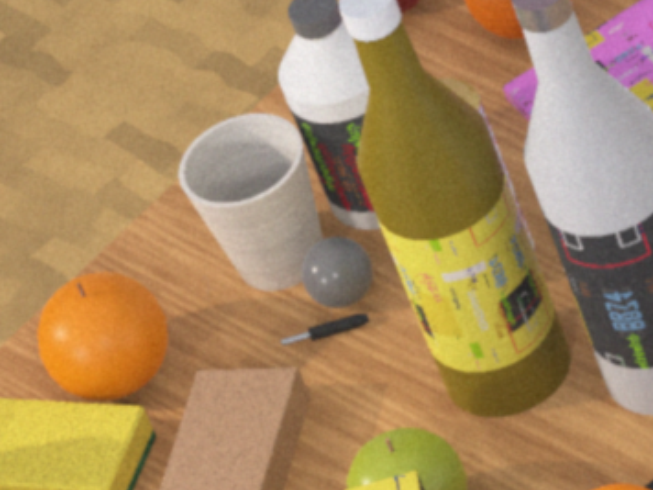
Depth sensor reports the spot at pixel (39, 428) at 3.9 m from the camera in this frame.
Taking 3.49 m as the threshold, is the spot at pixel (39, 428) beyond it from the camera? yes
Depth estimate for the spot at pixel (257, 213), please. 3.91 m
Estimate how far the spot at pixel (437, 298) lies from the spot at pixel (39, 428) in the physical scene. 0.37 m
